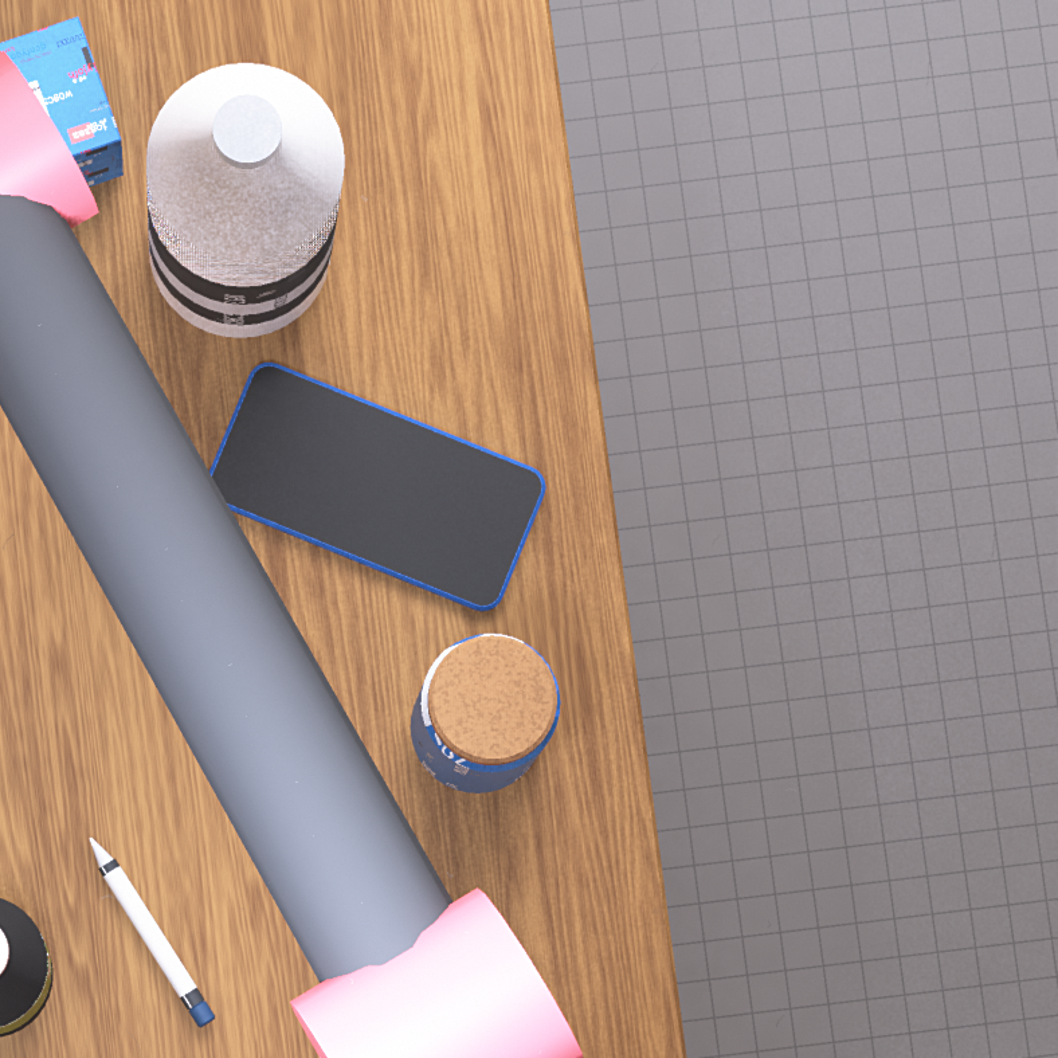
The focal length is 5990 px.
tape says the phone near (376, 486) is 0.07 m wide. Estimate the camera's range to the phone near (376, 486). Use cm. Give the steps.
Actual size ≈ 7.0 cm (given)
Edge pixels: (346, 558), (404, 416)
Size in the image = sqrt((404 - 346)^2 + (558 - 416)^2) = 153 px
Distance from the camera = focal length * actual size / size in the image = 5990 * 7.0 / 153 = 274.1 cm
